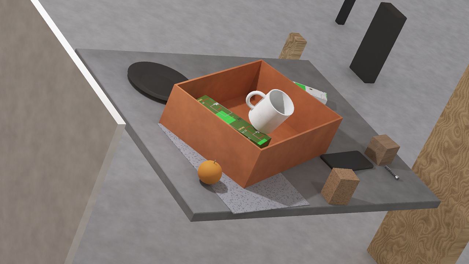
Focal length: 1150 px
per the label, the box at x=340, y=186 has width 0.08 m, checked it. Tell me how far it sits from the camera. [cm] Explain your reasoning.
Actual size = 8.0 cm (your figure)
Edge pixels: (326, 179), (353, 193)
Size in pixels = sqrt((353 - 326)^2 + (193 - 179)^2) = 30 px
Distance = focal length * actual size / size in pixels = 1150 * 8.0 / 30 = 306.7 cm
